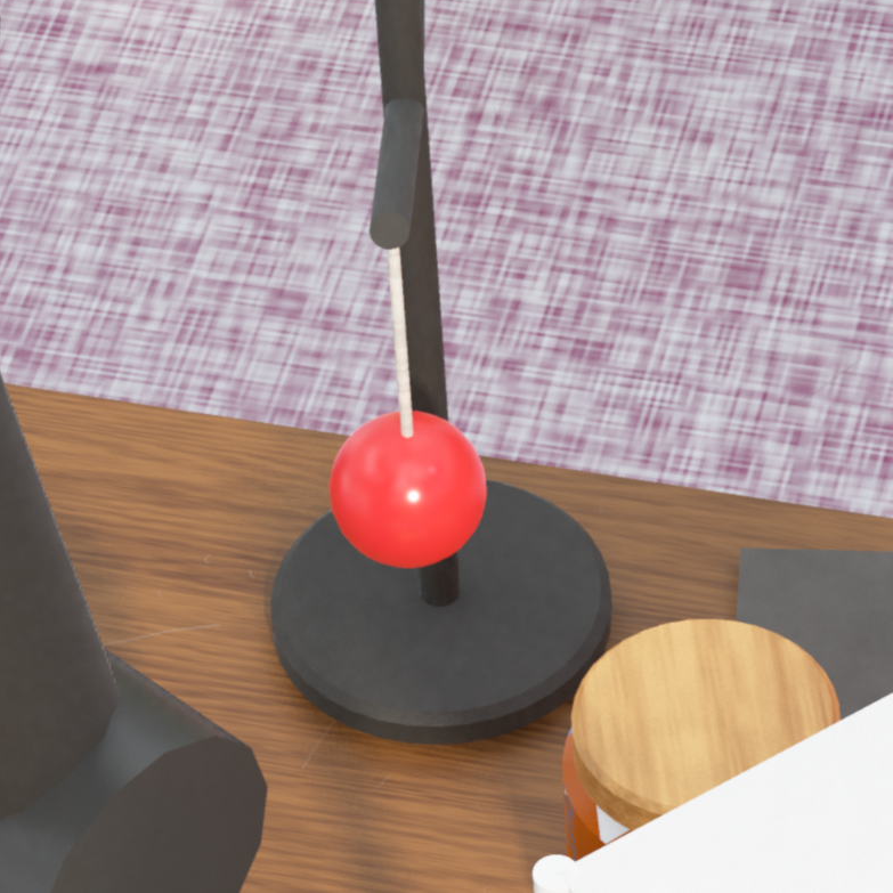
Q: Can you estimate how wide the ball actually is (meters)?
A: 0.04
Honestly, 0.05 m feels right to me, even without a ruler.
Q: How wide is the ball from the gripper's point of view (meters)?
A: 0.04
